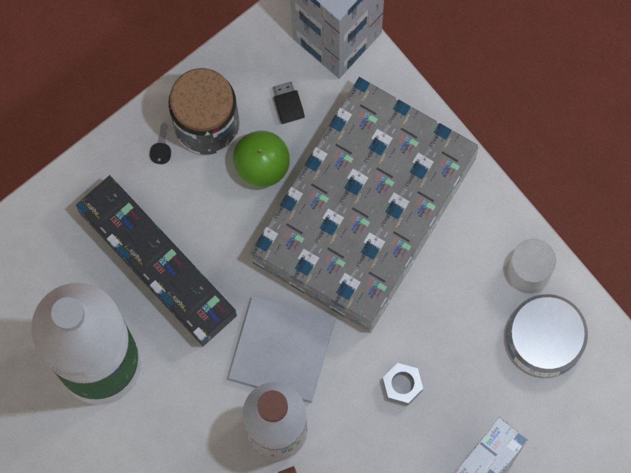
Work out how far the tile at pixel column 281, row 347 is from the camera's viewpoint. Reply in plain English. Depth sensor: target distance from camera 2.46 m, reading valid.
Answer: 2.46 m, as you mentioned.
